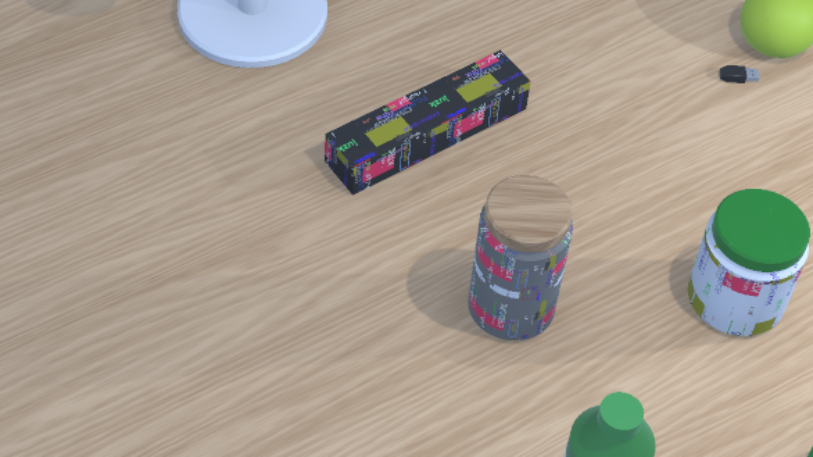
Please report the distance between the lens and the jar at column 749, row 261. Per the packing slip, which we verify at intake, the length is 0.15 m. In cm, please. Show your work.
True size = 15.0 cm (as stated)
Opposite edges: (726, 332), (773, 191)
Size in pixels = sqrt((773 - 726)**2 + (332 - 191)**2) = 149 px
Focal length ~ 1590 px
Distance = focal length * true size / size in pixels = 1590 * 15.0 / 149 = 160.1 cm
